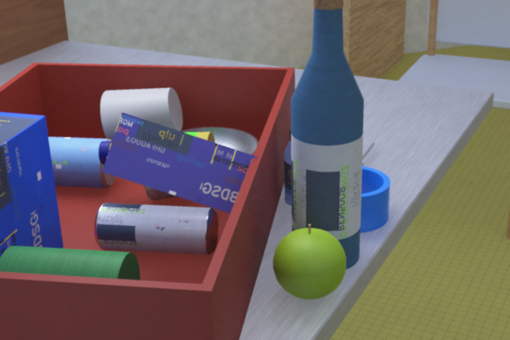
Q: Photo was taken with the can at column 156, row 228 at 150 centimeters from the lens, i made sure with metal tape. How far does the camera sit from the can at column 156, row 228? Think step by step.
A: Depth ≈ 150.0 cm, as given
So the depth is 150.0 cm.
